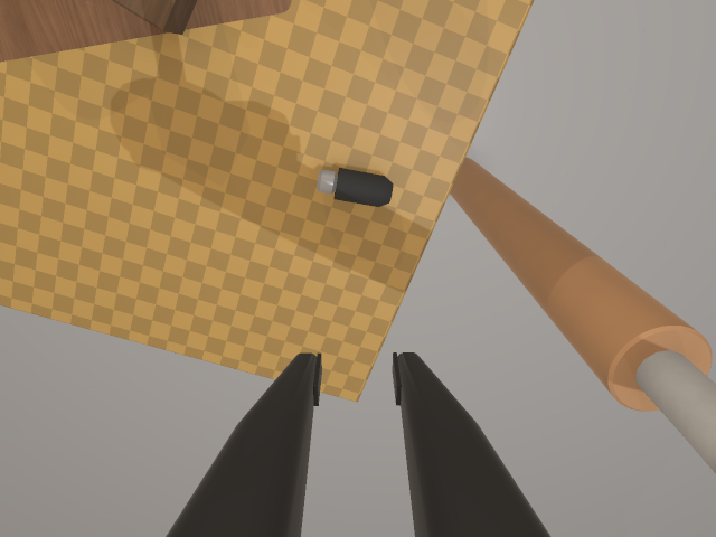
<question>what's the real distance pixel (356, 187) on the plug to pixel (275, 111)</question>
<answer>0.08 m</answer>
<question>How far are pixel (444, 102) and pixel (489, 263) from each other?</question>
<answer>0.92 m</answer>
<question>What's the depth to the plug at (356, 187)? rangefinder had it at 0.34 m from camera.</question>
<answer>0.34 m</answer>
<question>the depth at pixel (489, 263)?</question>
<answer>1.21 m</answer>
